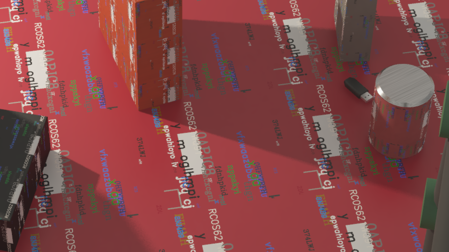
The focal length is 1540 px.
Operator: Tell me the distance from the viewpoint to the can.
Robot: 1.92 meters
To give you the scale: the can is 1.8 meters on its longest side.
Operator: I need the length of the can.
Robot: It looks closer to 0.13 meters, so I'd double-check that 1.8 meters.
